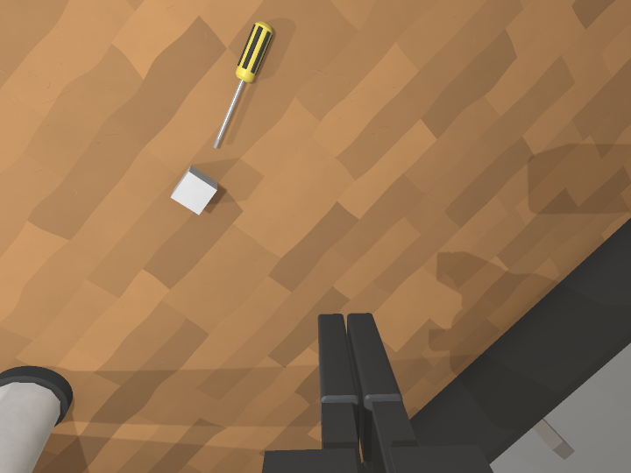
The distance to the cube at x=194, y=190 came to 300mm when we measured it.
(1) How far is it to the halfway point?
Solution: 150mm.
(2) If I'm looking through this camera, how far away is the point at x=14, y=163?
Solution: 287mm.
